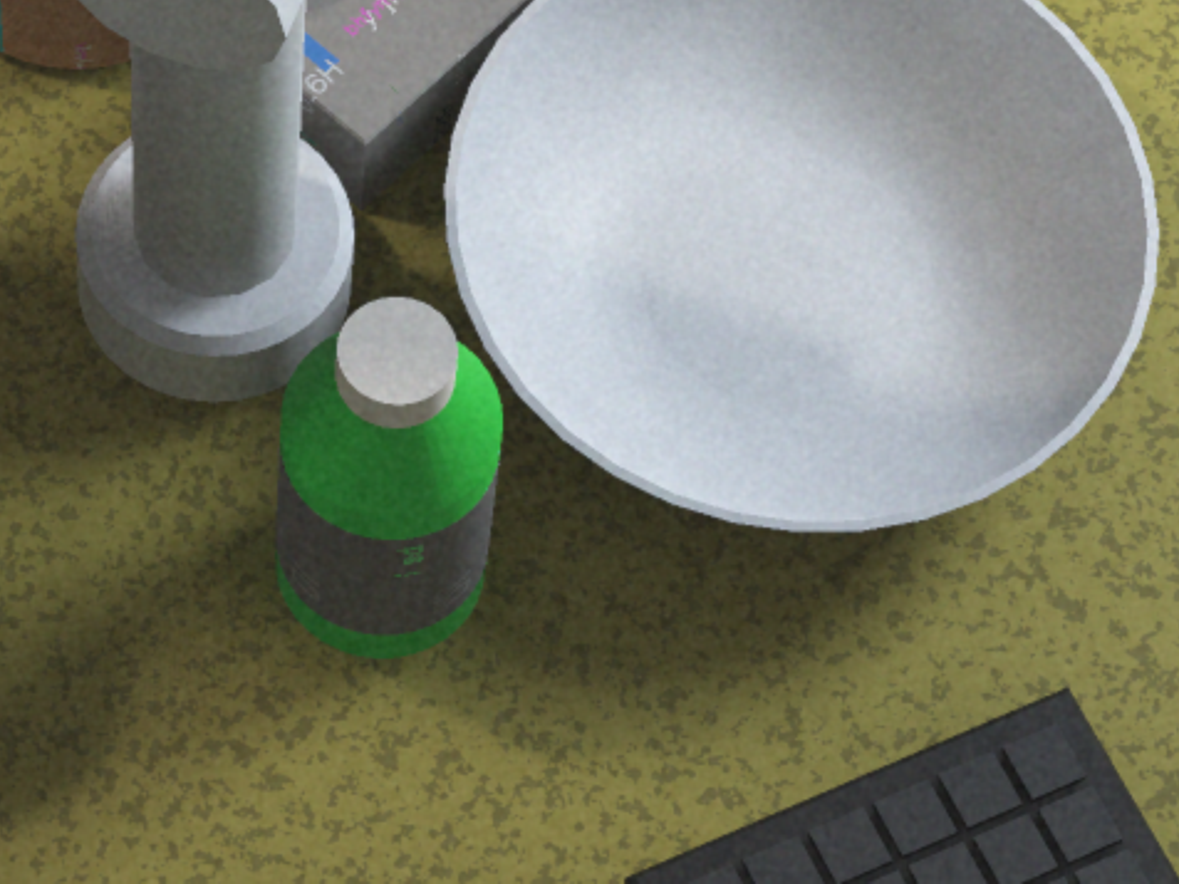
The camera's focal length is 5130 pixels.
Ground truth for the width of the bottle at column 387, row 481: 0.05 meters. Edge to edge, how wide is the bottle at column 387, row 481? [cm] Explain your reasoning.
Actual size ≈ 5.0 cm, as given
So the width is 5.0 cm.
